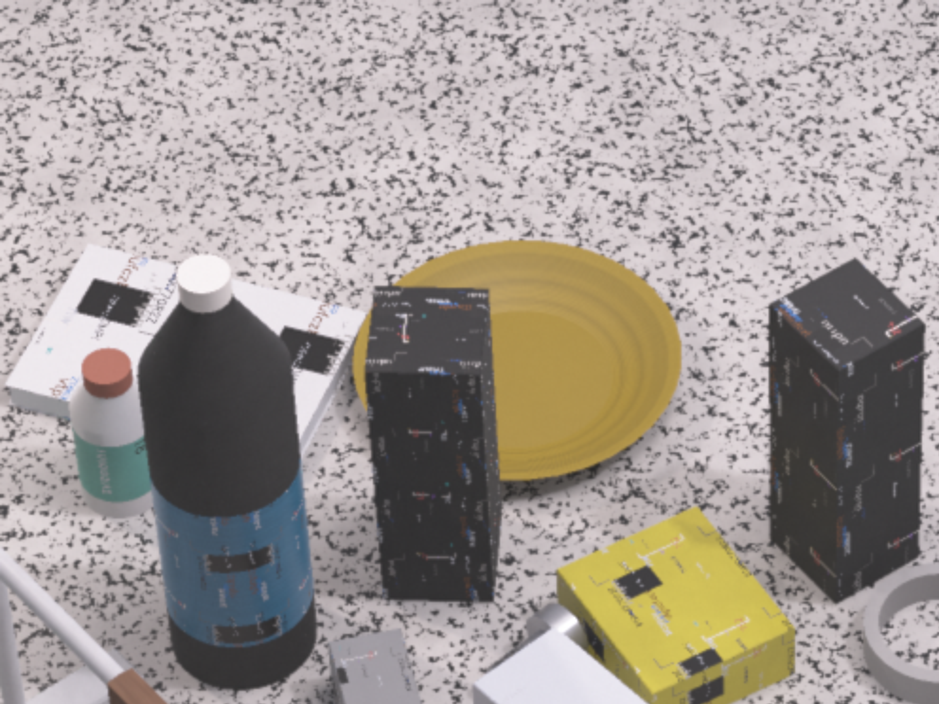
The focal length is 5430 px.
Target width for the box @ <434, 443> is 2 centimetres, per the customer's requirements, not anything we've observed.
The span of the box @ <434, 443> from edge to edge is 7 centimetres.
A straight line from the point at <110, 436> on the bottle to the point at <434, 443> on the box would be 22 centimetres long.
